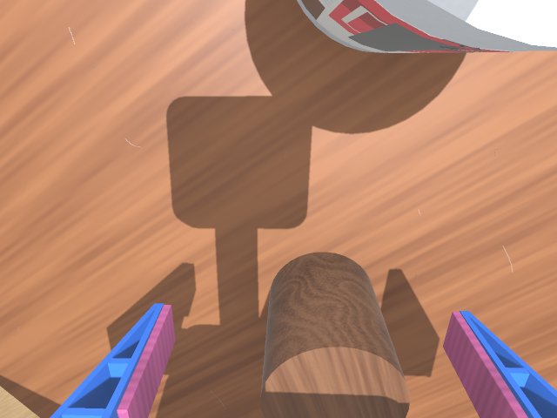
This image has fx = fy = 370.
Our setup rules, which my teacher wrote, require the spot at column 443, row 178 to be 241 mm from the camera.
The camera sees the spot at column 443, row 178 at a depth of 143 mm.
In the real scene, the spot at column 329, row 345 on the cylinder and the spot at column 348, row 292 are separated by 29 mm, point to point.
